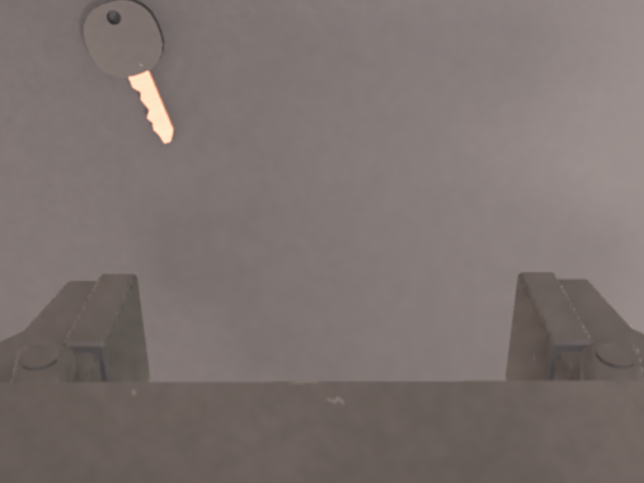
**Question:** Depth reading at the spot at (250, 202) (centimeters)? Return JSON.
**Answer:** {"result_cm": 23.8}

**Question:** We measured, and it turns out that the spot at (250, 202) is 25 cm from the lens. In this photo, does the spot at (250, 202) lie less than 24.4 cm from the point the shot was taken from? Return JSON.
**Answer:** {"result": false}

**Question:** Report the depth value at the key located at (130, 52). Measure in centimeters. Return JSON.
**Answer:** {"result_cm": 22.4}

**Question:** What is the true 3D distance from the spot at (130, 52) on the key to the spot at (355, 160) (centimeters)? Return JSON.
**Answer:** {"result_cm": 7.7}

